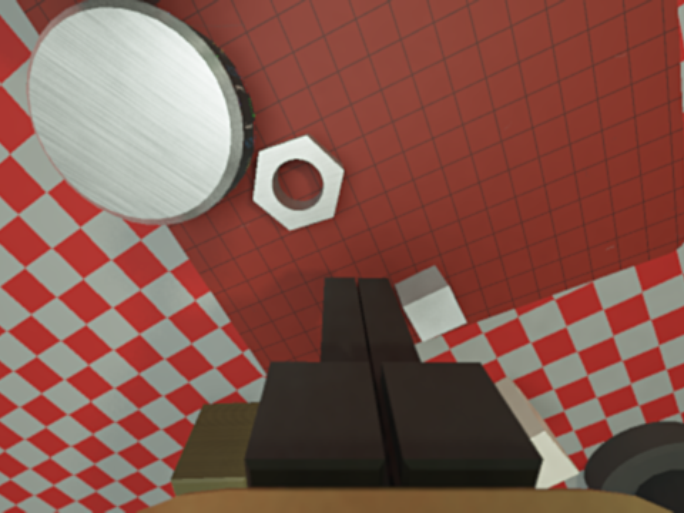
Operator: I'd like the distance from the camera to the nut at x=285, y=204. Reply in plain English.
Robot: Around 167 mm.
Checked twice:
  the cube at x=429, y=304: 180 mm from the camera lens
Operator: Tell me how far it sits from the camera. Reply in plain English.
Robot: I'll go with the given 180 mm.
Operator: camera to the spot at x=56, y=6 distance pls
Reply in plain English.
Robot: That's 146 mm.
